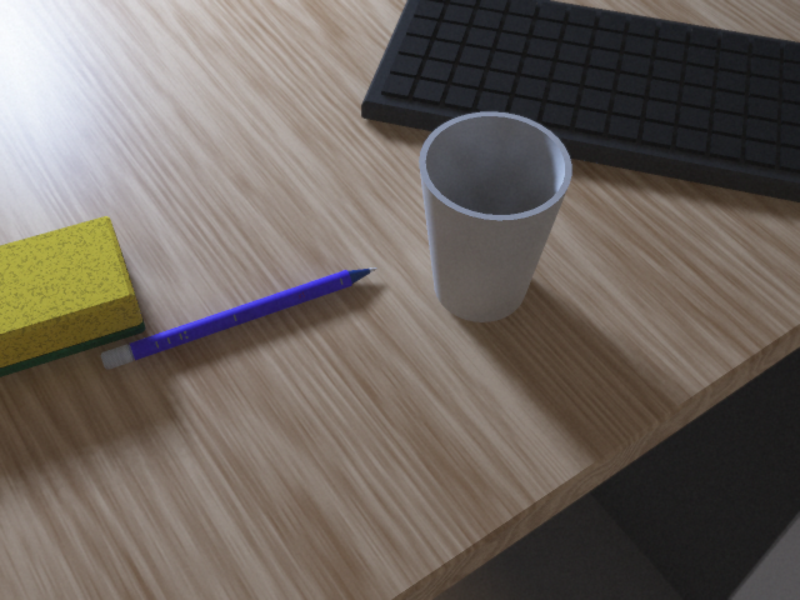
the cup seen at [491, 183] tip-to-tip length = 10 cm
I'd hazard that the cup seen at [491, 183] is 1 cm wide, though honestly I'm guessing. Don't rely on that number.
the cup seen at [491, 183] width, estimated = 6 cm
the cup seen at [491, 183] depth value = 46 cm
